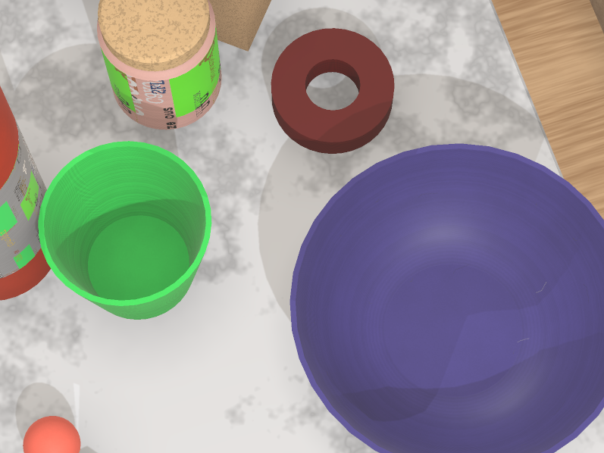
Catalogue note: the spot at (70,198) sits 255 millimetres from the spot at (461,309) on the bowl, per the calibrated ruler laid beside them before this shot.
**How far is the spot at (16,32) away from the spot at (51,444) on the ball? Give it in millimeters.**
approximately 291 millimetres

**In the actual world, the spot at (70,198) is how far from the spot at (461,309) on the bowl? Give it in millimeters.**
255 millimetres

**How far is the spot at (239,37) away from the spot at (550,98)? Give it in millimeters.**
approximately 1054 millimetres

